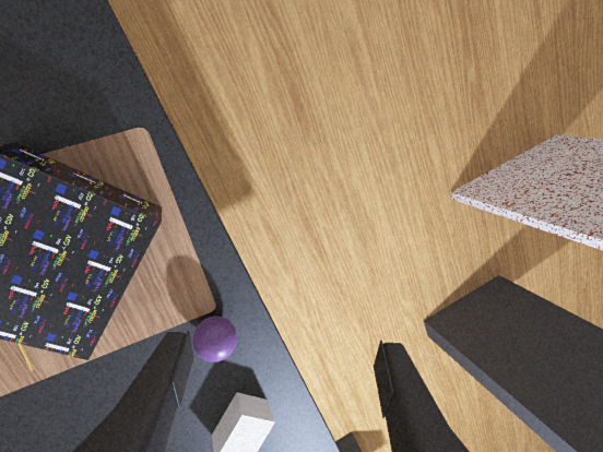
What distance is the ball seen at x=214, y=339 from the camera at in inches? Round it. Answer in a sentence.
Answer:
The distance from the camera to the ball seen at x=214, y=339 is 17 inches.
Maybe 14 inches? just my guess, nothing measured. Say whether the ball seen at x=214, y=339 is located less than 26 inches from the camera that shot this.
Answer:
Yes
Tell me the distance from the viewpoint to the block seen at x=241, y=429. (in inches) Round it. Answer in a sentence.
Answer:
Seen from the camera, the block seen at x=241, y=429 lies at a depth of 20 inches.
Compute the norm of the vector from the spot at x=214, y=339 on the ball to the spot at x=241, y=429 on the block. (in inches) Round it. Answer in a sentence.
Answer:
Going straight from the spot at x=214, y=339 on the ball to the spot at x=241, y=429 on the block covers 7 inches.
